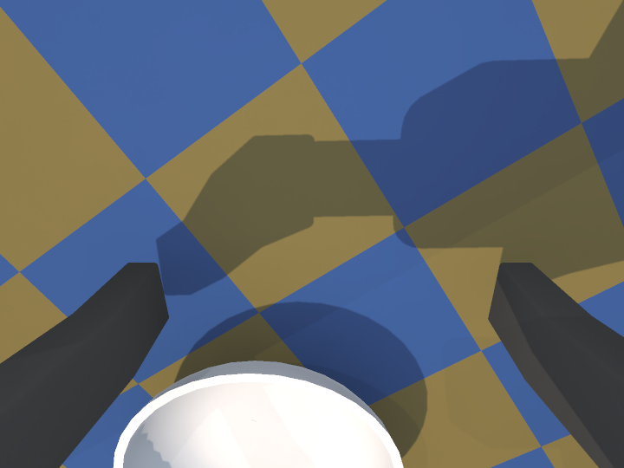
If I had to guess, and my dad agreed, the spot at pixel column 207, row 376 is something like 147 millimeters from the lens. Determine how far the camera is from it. Roughly 113 millimeters.
